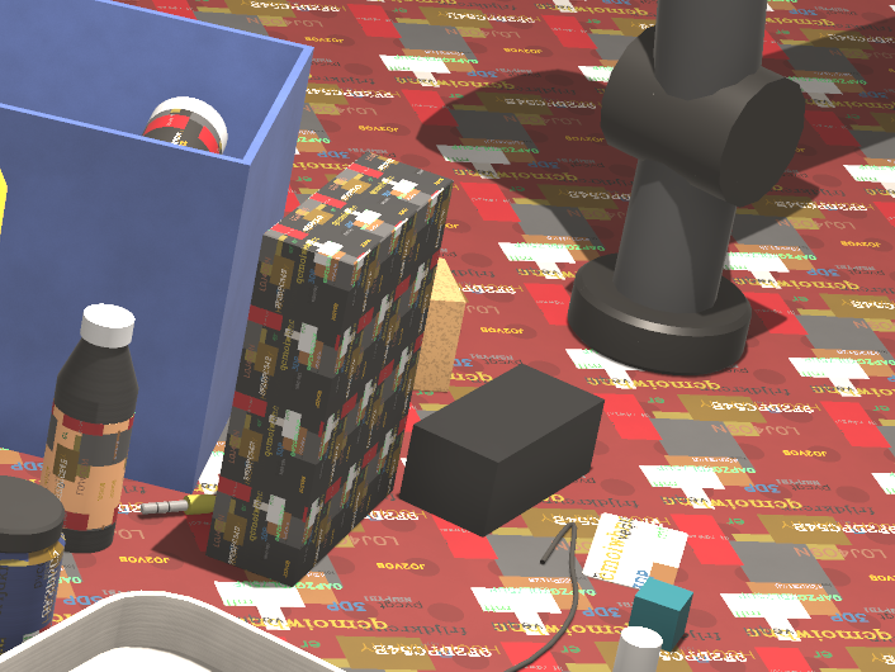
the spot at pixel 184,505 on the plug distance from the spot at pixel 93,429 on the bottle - 0.12 m
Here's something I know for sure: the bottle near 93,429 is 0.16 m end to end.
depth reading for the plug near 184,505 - 2.97 m
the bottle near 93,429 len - 0.16 m
